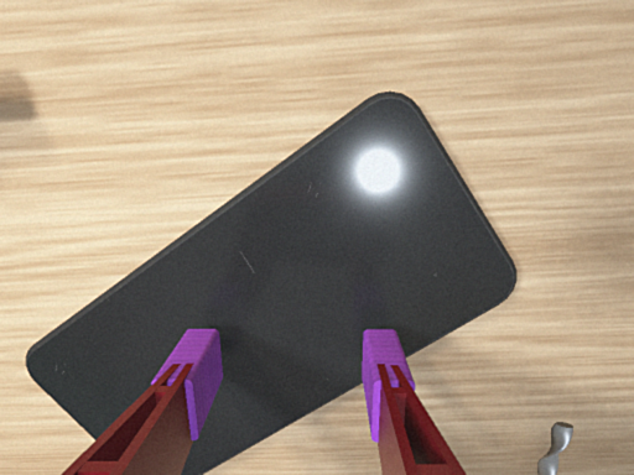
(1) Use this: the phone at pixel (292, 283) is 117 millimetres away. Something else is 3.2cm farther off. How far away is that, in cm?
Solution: 14.9cm.
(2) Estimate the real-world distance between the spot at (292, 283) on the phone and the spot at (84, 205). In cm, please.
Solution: 7.1cm.
